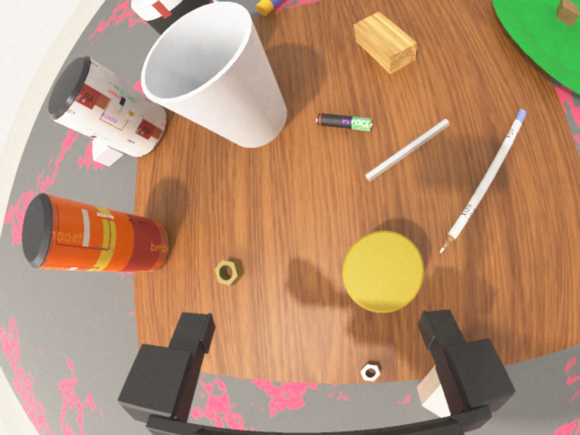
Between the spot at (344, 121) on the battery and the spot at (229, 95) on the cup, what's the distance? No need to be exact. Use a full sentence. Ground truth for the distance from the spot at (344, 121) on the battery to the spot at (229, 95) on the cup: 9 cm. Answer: A string stretched from the spot at (344, 121) on the battery to the spot at (229, 95) on the cup would measure 9 cm.
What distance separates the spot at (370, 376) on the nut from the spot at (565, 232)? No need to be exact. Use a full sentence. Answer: The 3D distance between the spot at (370, 376) on the nut and the spot at (565, 232) comes to 18 cm.
